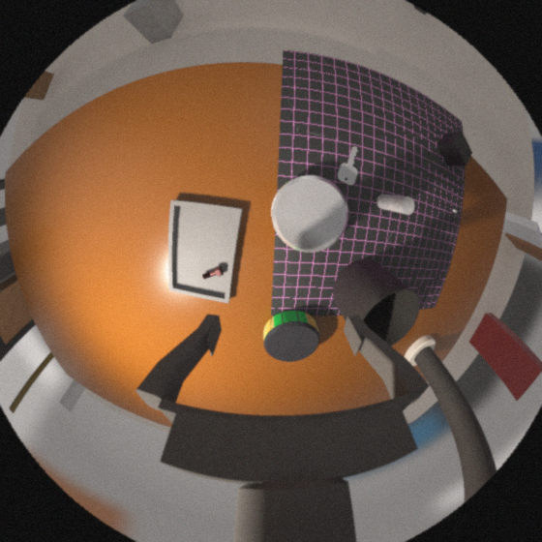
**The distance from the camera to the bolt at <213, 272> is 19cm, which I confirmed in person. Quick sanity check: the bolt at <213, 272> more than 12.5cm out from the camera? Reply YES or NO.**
YES

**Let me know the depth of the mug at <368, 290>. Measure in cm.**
14.8cm from the camera.

